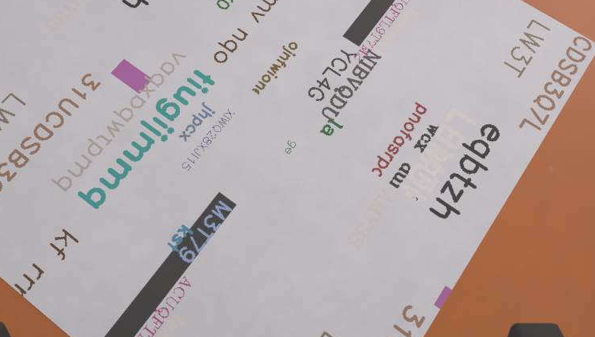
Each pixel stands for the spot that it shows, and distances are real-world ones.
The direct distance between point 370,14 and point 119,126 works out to 0.112 metres.
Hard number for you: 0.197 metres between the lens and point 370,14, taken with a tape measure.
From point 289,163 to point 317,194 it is 0.016 metres.
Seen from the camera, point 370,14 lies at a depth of 0.197 metres.
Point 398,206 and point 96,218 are 0.112 metres apart.
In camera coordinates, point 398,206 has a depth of 0.175 metres.
